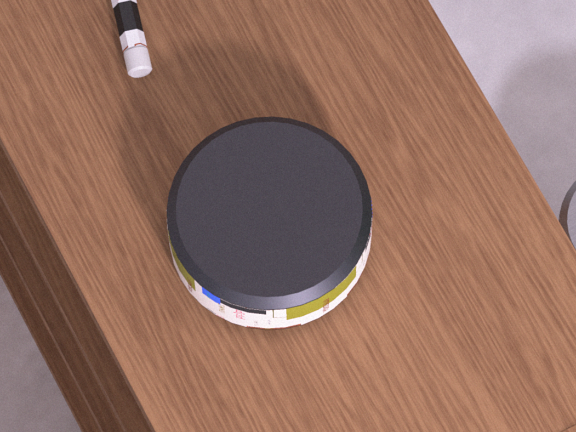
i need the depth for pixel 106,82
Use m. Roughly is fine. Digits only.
1.3
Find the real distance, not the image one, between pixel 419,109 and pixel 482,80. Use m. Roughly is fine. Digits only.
0.5
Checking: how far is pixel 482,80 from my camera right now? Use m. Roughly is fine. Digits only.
1.8
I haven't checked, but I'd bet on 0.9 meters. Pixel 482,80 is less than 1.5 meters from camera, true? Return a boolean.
false
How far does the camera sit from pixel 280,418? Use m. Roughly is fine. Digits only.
1.3
